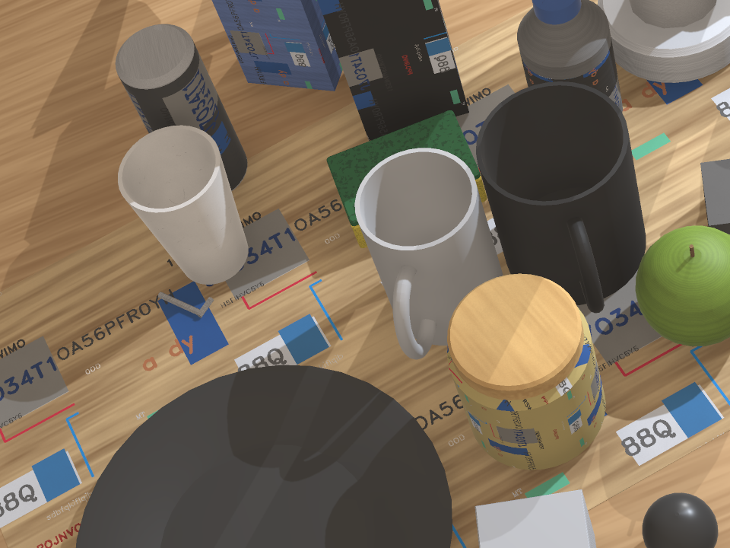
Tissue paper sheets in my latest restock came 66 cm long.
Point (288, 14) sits 122.7 cm from the camera.
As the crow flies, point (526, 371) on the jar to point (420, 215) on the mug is 17.8 cm.
